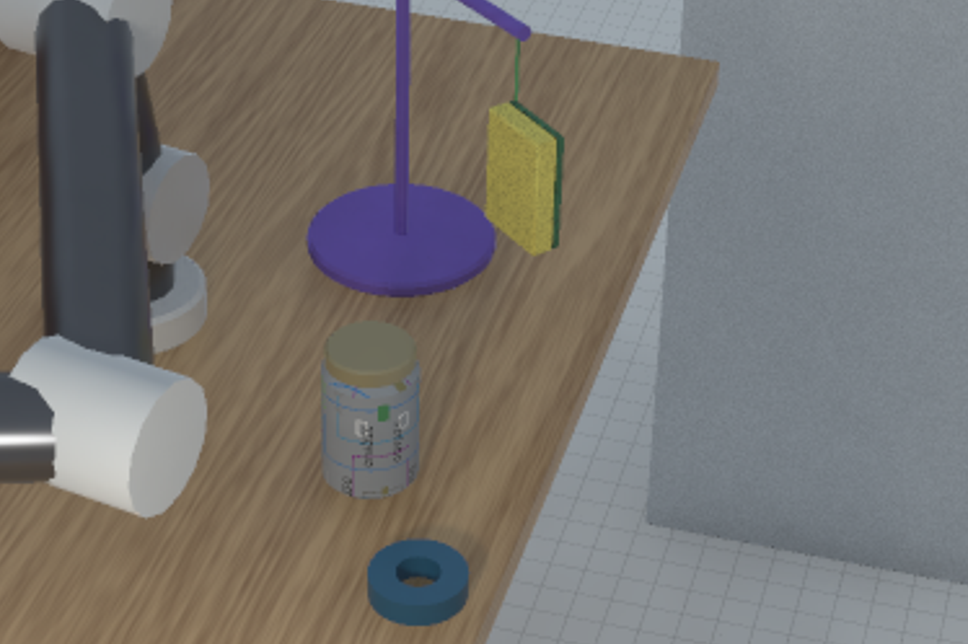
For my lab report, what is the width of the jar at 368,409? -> 0.2ft
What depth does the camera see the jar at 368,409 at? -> 6.1ft
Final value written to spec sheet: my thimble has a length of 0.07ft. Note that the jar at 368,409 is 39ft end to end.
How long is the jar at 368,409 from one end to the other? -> It looks closer to 0.4ft, so I'd double-check that 39ft.
